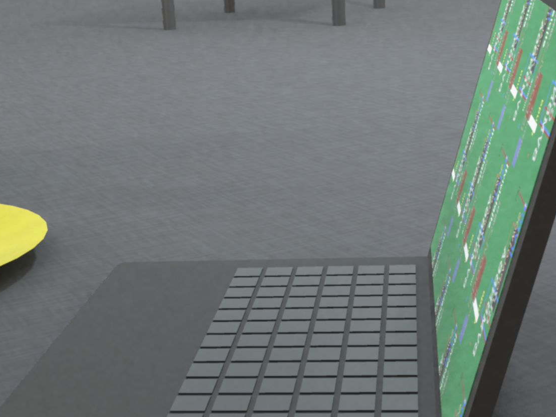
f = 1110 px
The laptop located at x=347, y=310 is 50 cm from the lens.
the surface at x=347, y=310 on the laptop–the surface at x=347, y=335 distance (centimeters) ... 3
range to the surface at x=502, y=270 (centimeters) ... 33
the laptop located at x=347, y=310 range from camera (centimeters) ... 50
